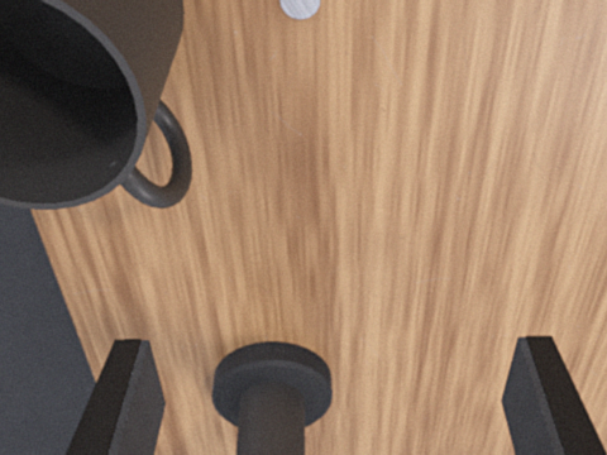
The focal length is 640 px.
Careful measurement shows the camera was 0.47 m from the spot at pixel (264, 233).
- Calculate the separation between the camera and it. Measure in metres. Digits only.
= 0.47
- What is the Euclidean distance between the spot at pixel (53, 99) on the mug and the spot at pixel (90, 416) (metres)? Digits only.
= 0.283
